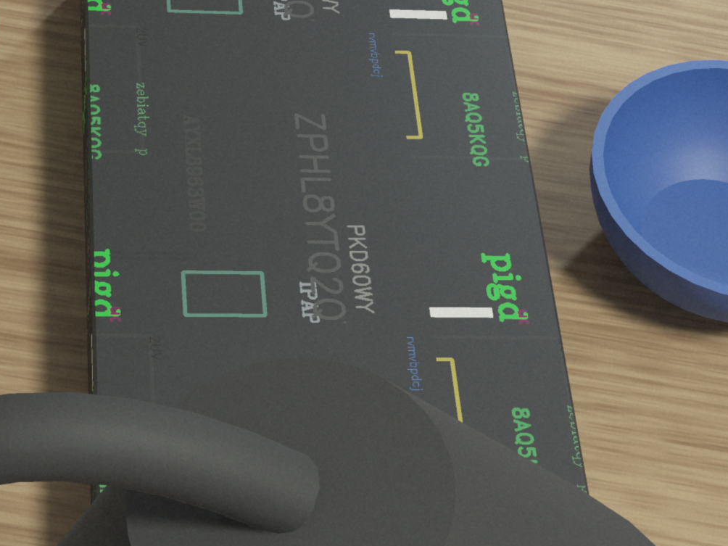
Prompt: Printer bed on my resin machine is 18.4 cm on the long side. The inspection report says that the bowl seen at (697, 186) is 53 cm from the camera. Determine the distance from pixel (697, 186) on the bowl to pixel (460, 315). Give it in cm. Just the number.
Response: 8.7

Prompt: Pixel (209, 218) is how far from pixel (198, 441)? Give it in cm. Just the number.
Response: 25.9

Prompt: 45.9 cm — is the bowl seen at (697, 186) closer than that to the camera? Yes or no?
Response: No.

